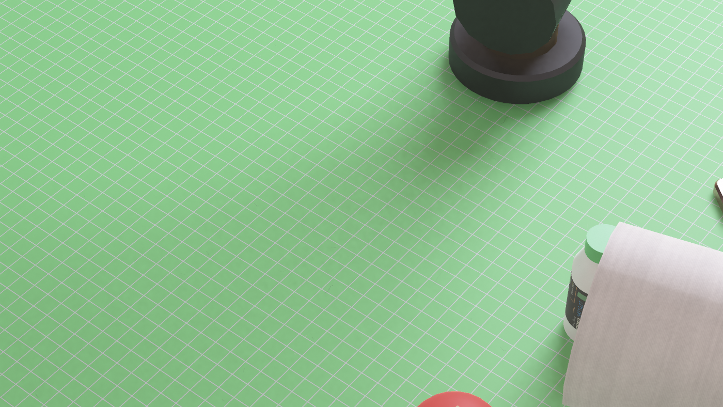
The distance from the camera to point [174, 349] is 114.4 cm.
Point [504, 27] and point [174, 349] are 41.2 cm apart.
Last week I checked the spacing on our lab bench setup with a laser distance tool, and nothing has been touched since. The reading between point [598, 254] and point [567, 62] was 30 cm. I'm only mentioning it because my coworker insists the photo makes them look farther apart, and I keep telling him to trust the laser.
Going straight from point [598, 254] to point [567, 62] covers 30 cm.
